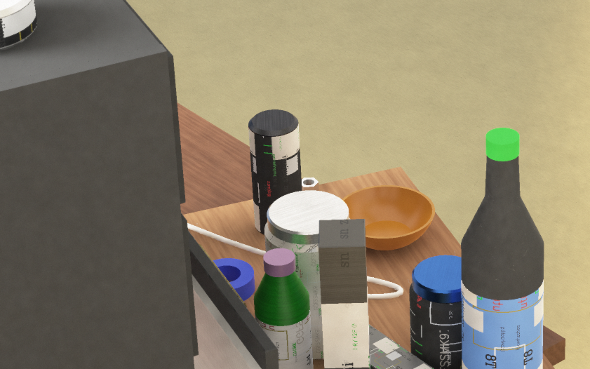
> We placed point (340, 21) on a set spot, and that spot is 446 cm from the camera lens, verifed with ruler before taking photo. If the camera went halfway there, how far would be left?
That comes to 223 cm.
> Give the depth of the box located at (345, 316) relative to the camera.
The camera is 210 cm from the box located at (345, 316).
